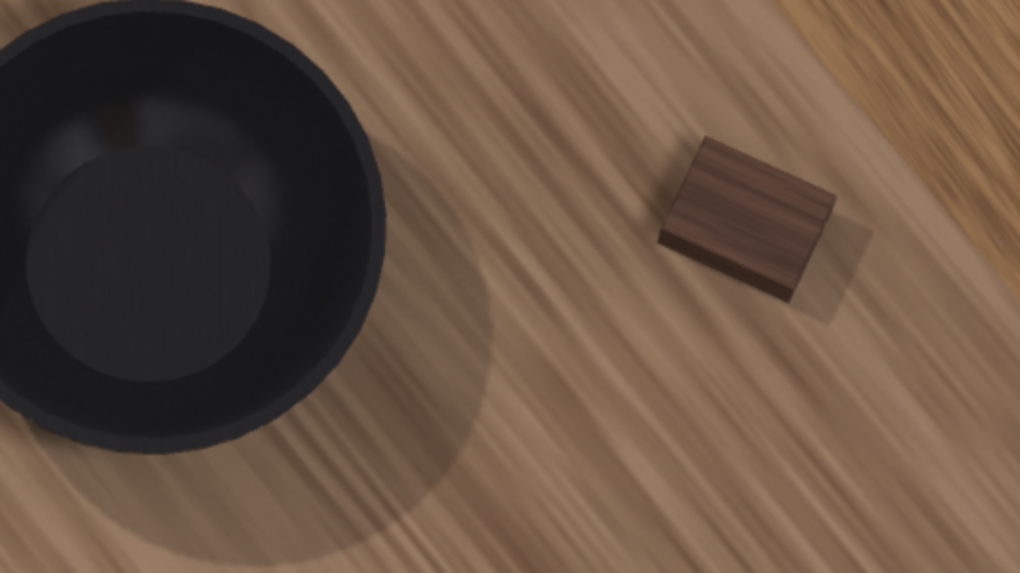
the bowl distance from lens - 6 feet
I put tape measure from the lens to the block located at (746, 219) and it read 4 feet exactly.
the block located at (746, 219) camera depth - 4 feet
